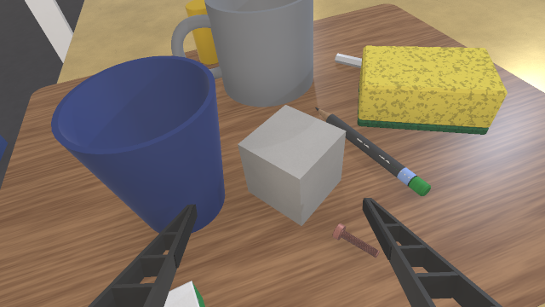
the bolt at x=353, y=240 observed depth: 7.3 inches
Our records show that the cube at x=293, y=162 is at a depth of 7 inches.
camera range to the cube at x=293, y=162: 7 inches
